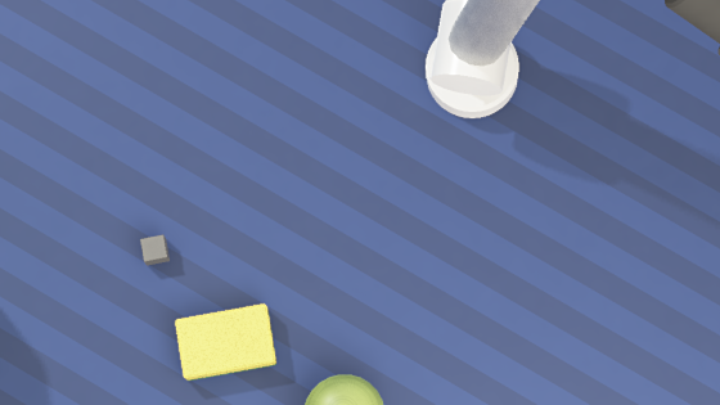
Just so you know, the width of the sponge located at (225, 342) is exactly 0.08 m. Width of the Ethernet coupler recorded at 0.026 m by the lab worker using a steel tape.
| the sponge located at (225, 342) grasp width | 0.08 m |
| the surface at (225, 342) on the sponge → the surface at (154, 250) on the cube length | 0.16 m |
